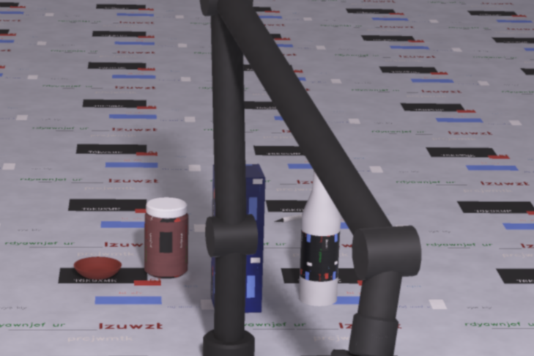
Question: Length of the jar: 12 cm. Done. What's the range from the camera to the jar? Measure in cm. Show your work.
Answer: True size: about 12.0 cm (as stated)
Endpoints: (166, 198), (166, 278)
Size in pixels = 278 - 198 = 80 px
Focal length: about 1610 px
Distance = focal length * true size / size in pixels = 1610 * 12.0 / 80 = 241.5 cm
